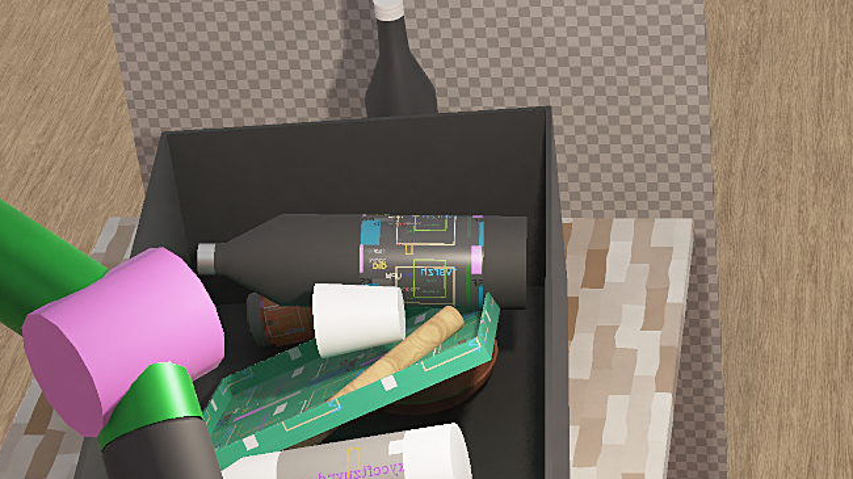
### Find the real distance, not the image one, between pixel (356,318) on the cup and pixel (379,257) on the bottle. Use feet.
approximately 0.3 ft

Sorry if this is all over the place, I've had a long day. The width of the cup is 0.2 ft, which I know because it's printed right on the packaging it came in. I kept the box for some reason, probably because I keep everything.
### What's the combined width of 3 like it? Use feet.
0.6 ft

